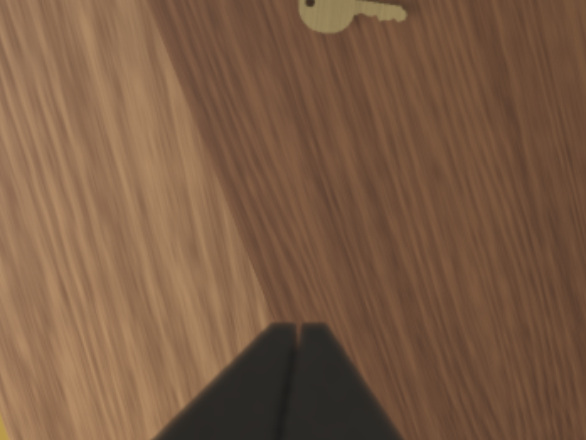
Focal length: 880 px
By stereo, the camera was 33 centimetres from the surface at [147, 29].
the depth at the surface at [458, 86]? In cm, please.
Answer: 32.8 centimetres
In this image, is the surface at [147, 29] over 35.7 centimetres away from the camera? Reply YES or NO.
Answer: NO
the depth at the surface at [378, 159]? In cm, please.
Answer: 34.2 centimetres
